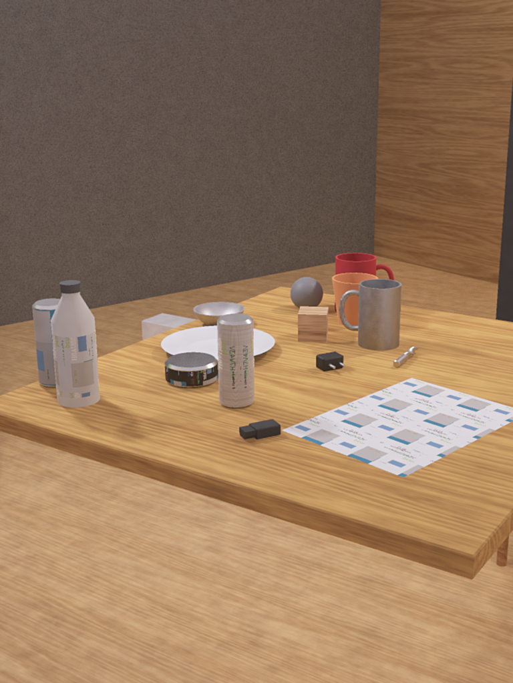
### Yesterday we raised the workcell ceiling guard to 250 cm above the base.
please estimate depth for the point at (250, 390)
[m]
Depth: 1.35 metres.

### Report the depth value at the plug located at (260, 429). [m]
I'd estimate 1.25 metres.

